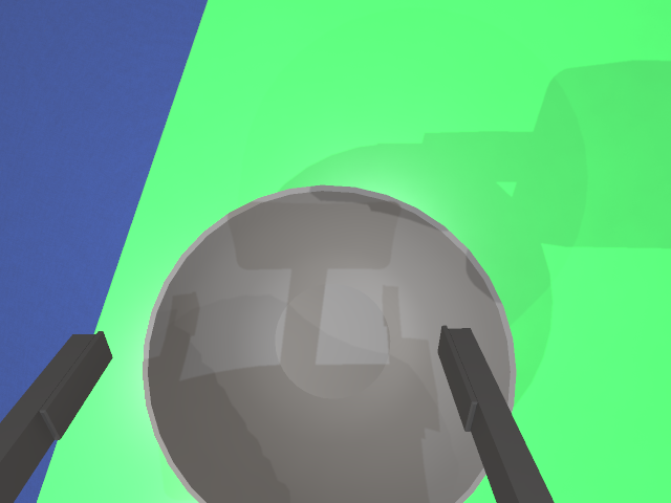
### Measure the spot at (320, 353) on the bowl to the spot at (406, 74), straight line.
0.2 m.

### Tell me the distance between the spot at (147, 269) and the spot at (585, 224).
0.304 m.

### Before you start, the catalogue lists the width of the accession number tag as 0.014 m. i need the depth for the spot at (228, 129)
0.281 m.

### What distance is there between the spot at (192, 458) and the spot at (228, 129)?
0.208 m.

